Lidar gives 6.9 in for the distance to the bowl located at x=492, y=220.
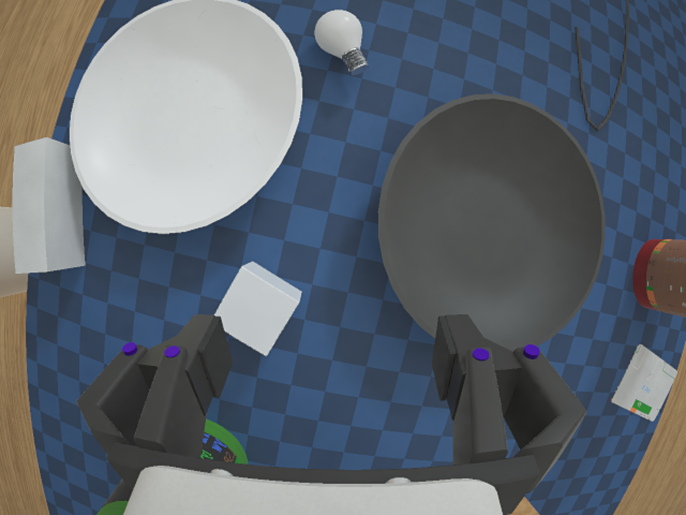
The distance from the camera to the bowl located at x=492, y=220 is 6.9 in.
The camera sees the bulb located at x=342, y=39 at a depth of 5.8 in.
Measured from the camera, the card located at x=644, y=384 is 7.7 in away.
